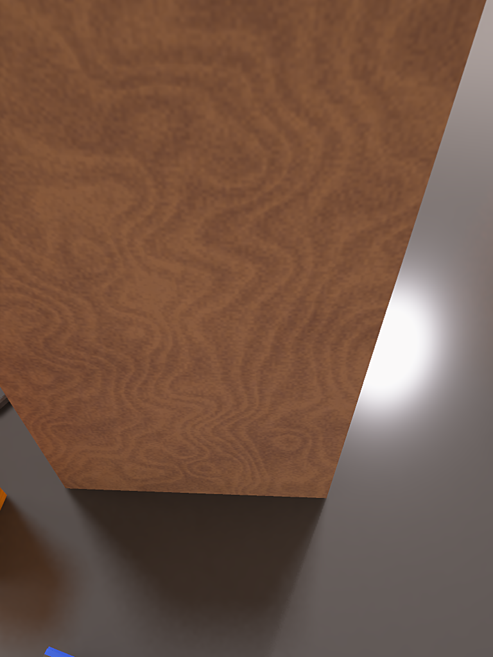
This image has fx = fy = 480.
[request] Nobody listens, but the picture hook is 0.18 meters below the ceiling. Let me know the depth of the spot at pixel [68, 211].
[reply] 0.156 meters
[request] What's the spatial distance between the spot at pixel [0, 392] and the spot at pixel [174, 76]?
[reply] 0.31 meters
